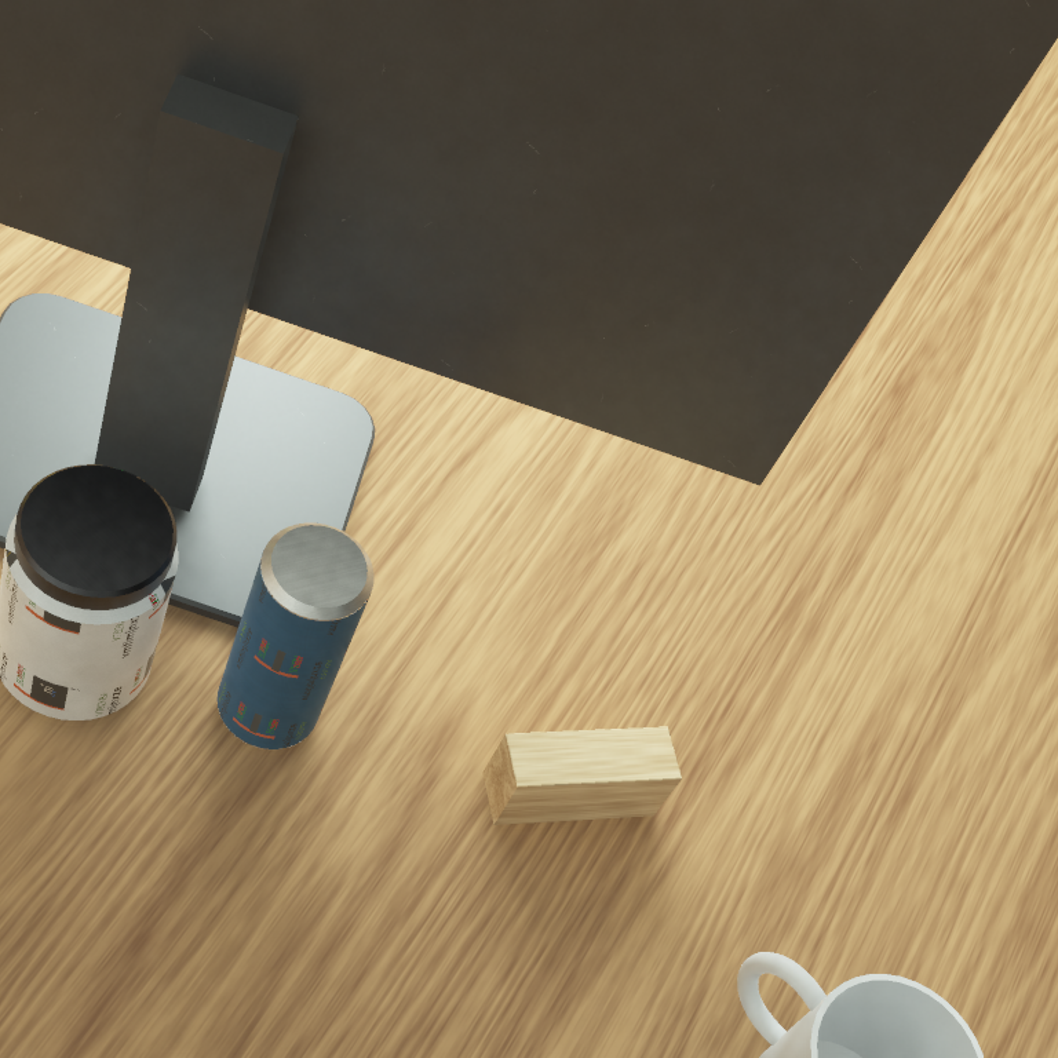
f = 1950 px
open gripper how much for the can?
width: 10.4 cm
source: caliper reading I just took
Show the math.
Actual size = 10.4 cm, as given
No estimate is needed, so the answer is 10.4 cm.
